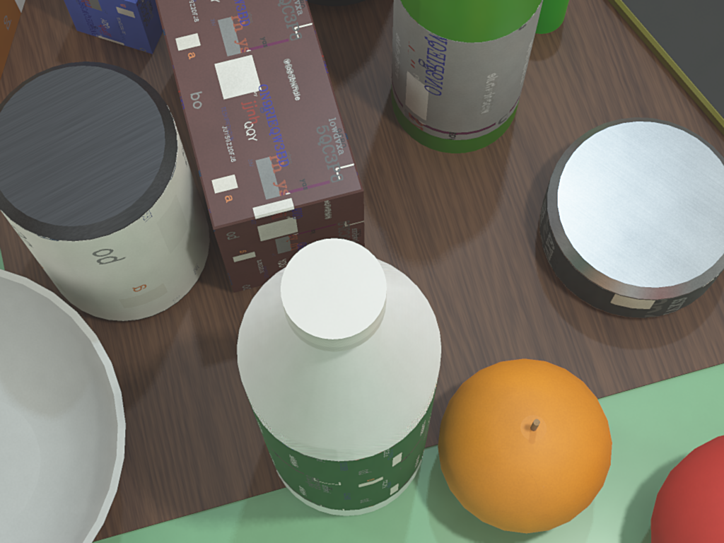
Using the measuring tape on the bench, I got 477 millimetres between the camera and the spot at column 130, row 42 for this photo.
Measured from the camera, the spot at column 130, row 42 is 477 millimetres away.
